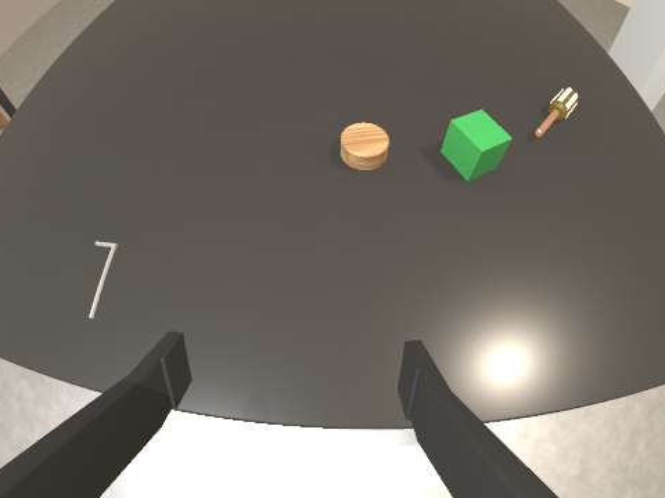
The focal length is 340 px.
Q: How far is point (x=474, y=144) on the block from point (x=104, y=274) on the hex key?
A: Around 34.2 cm.
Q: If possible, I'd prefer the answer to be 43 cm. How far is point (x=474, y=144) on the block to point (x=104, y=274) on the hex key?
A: Around 34.2 cm.
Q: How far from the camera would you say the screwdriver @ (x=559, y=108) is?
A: Around 32.5 cm.
